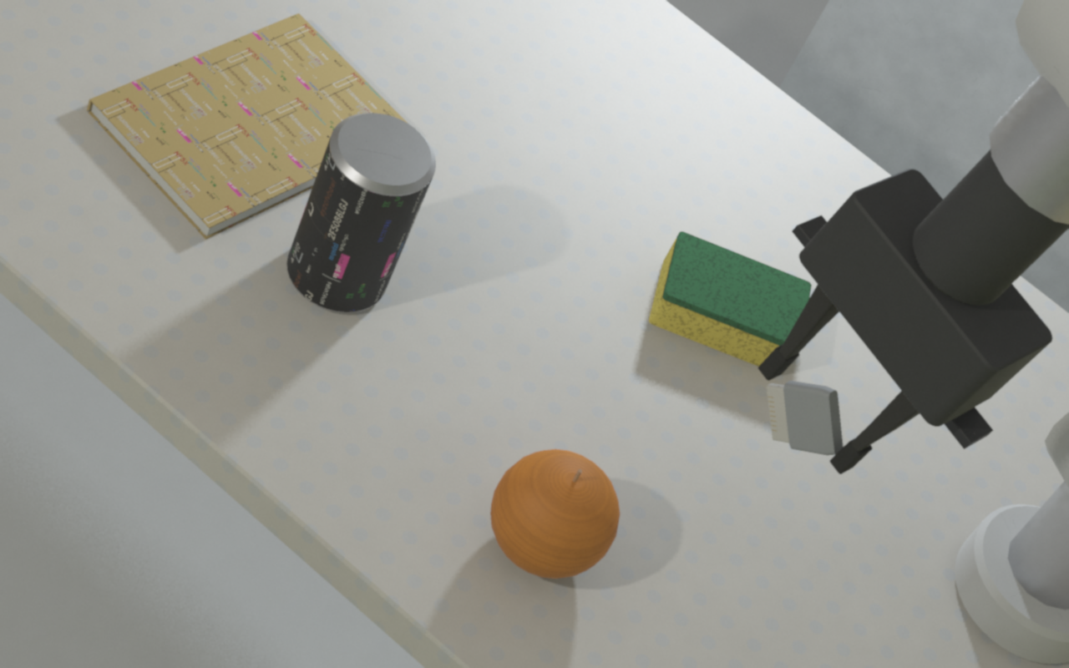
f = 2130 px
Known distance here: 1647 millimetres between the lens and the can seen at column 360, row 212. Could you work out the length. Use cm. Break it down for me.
Distance from the camera ≈ 164.7 cm (your figure)
Edges: (321, 306), (397, 118)
Span in the image = sqrt((397 - 321)^2 + (306 - 118)^2) = 203 px
Actual span = distance from the camera * span in the image / focal length = 164.7 * 203 / 2130 = 15.7 cm
